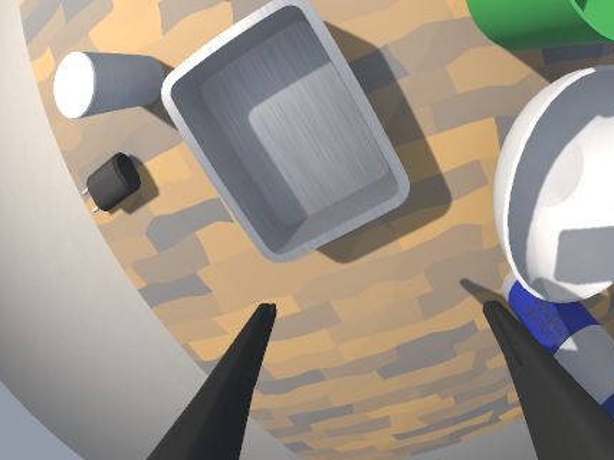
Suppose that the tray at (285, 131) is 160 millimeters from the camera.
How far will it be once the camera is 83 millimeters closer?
77 millimeters

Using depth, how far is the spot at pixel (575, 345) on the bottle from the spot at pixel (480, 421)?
~223 millimeters

